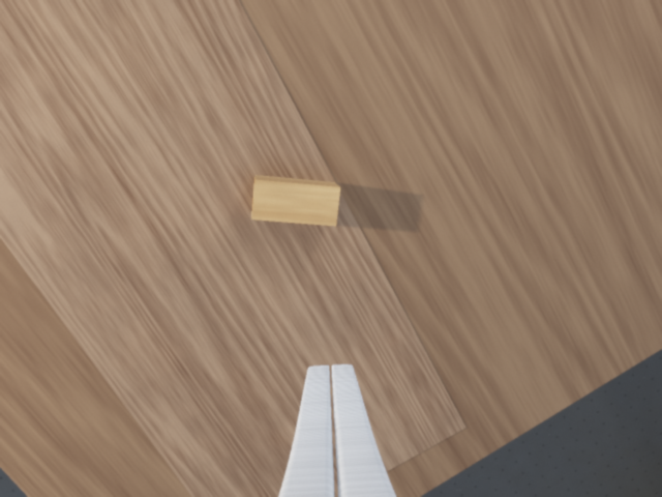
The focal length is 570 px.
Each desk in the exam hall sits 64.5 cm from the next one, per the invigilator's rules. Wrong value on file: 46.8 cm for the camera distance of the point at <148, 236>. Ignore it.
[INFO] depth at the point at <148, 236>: 39.5 cm
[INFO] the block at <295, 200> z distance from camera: 37.6 cm
